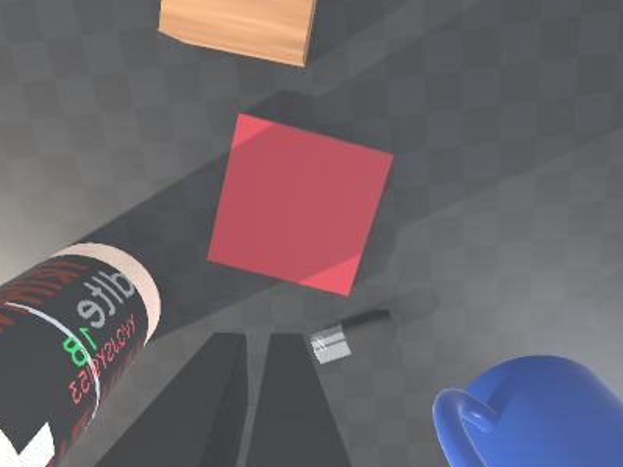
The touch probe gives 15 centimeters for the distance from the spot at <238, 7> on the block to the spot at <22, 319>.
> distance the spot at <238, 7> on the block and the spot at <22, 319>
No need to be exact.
Straight-line distance, the spot at <238, 7> on the block to the spot at <22, 319>: 15 centimeters.
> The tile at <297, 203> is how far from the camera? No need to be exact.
In camera coordinates, the tile at <297, 203> has a depth of 23 centimeters.
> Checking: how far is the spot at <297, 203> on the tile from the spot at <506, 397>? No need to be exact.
Straight-line distance, the spot at <297, 203> on the tile to the spot at <506, 397>: 16 centimeters.
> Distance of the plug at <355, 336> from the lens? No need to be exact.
The distance from the camera to the plug at <355, 336> is 24 centimeters.
